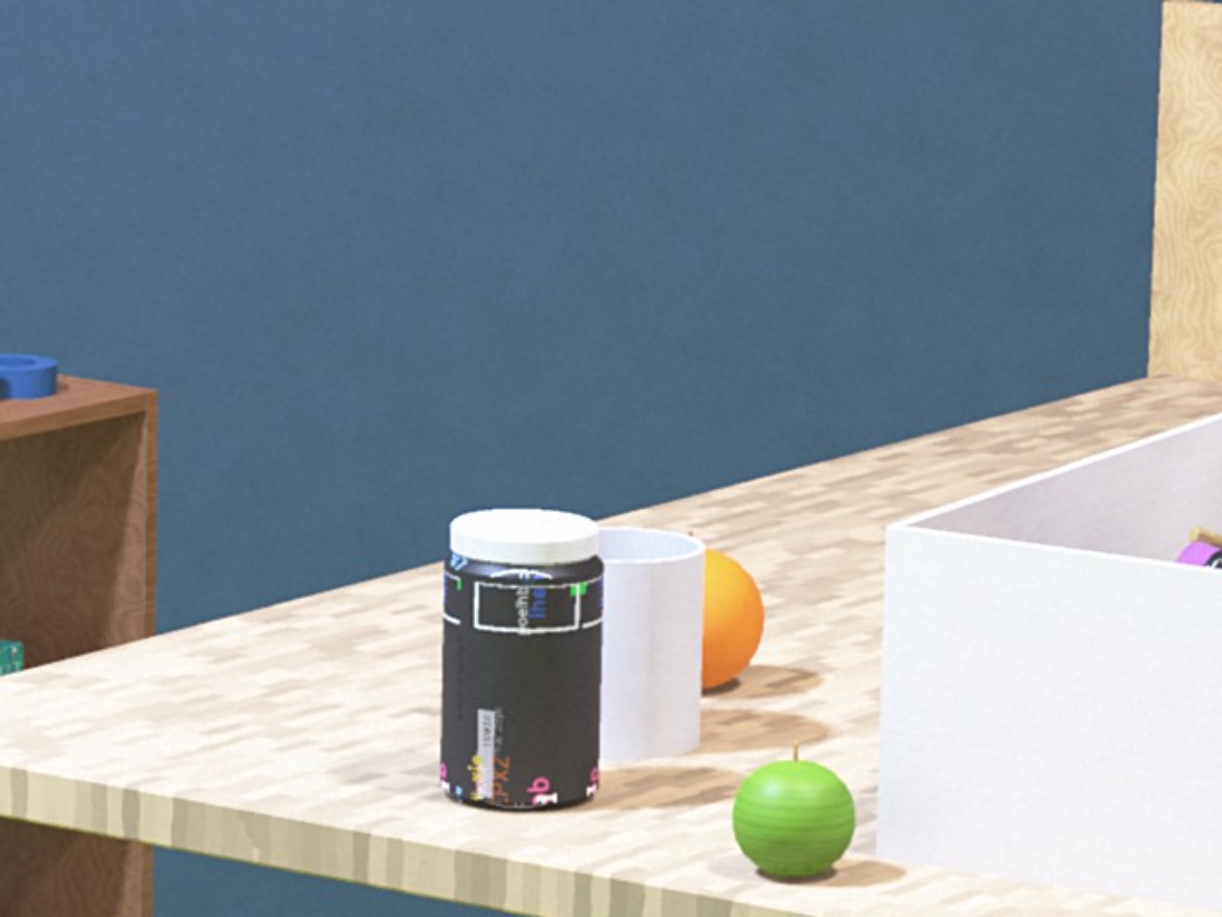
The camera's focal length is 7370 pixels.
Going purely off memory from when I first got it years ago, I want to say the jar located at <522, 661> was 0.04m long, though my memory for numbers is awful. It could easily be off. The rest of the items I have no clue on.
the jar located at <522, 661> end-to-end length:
0.15m.
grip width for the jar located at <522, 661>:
0.08m.
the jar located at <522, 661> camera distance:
3.75m.
